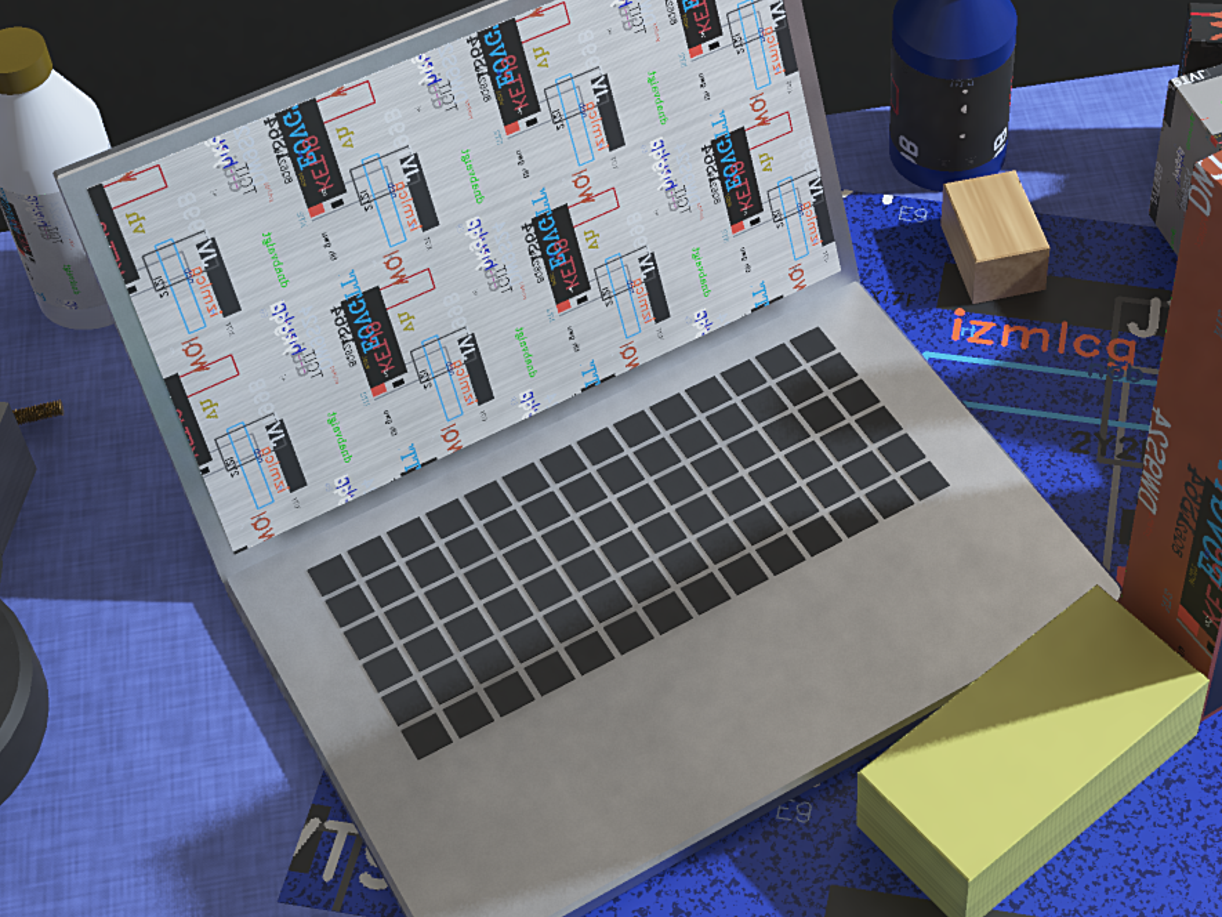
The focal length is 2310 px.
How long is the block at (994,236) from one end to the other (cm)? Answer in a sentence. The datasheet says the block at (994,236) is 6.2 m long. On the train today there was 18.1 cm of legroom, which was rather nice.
That 6.2 m doesn't fit this picture. I'd estimate 6.2 cm.
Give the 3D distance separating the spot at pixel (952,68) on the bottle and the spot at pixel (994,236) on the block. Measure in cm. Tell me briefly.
Looks like 8.3 cm.
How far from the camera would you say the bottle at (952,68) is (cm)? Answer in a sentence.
The bottle at (952,68) sits about 111.1 cm away.
